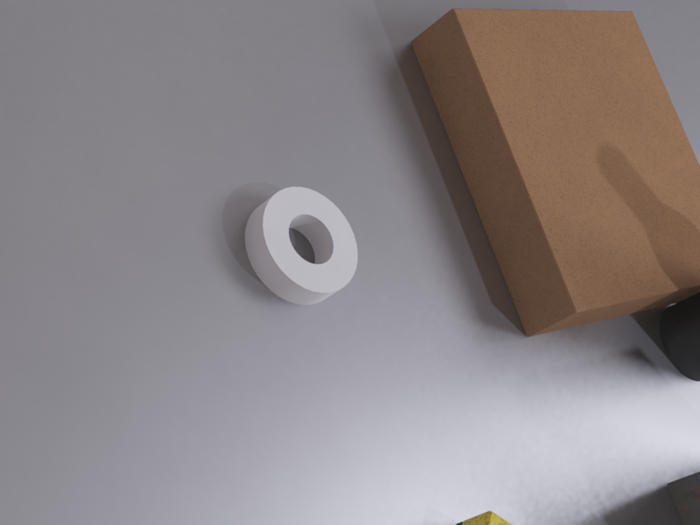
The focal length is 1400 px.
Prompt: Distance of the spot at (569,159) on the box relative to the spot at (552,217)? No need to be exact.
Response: 6 cm

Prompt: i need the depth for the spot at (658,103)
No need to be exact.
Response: 105 cm

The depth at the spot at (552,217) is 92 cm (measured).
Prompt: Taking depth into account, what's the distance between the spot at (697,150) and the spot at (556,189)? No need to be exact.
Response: 26 cm

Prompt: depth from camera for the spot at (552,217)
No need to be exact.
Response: 92 cm

